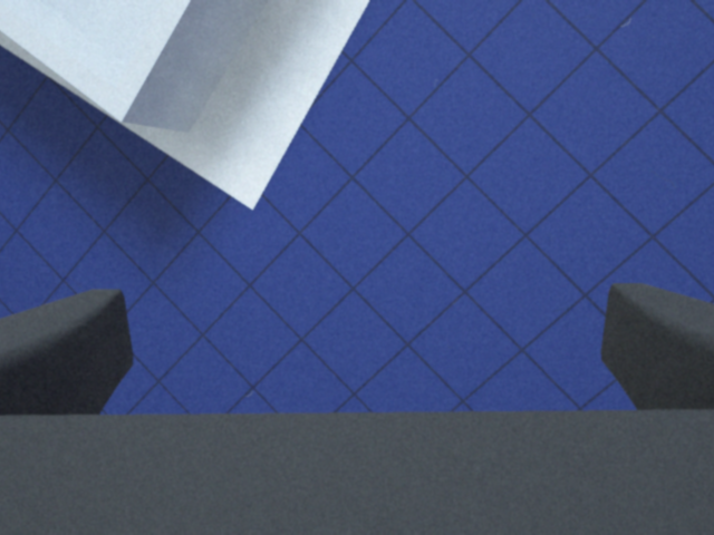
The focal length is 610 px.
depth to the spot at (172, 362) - 25.3 cm
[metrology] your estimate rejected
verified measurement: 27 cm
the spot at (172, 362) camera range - 27 cm
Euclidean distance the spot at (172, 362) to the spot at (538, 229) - 16.5 cm
